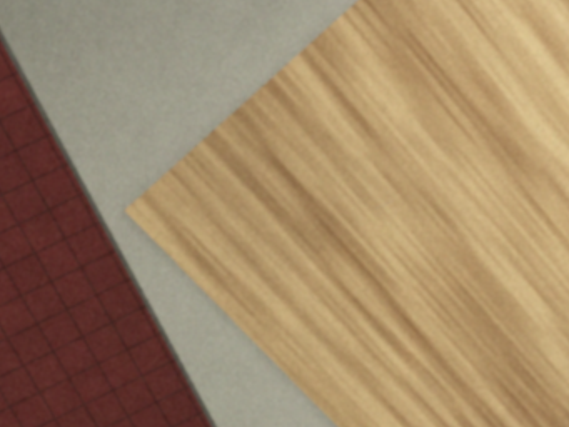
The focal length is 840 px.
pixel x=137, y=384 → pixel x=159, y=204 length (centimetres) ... 93.8
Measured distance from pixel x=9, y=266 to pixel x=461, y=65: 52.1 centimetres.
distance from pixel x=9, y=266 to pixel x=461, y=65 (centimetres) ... 52.1
